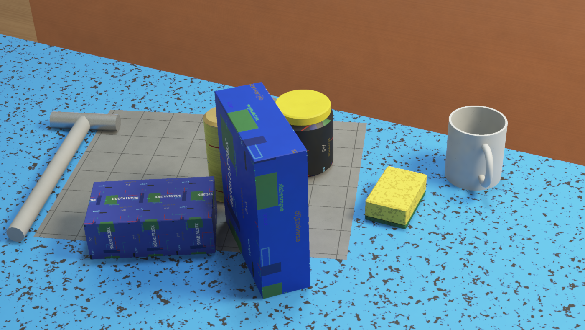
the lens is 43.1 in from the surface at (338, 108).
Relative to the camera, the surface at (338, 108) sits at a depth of 43.1 in.
